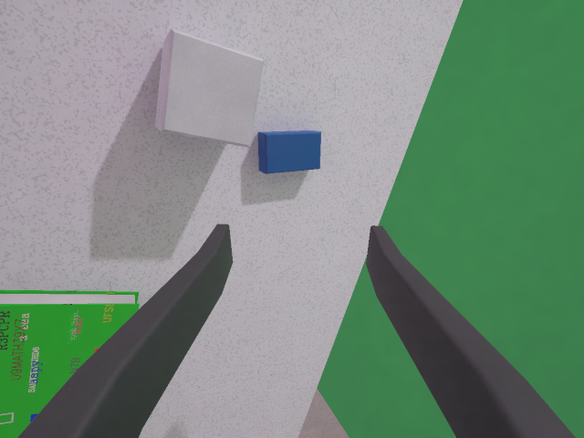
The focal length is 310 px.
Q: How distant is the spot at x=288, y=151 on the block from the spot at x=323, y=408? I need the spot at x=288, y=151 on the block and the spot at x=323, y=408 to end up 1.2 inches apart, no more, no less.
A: 73.9 inches
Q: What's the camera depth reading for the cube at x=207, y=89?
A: 5.1 inches
